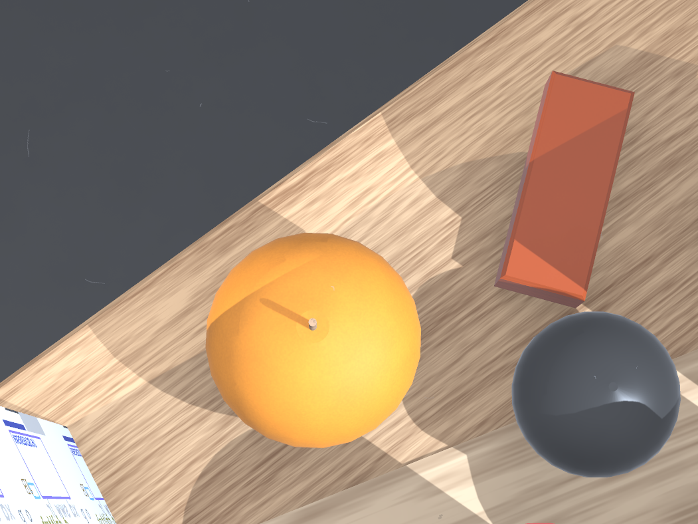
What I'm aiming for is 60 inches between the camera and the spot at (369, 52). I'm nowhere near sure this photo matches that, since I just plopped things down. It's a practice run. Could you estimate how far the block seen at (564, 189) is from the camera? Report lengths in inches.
Approx. 19 inches
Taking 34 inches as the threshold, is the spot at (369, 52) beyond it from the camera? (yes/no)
Yes
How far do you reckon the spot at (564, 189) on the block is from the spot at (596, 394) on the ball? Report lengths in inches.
Approx. 3 inches
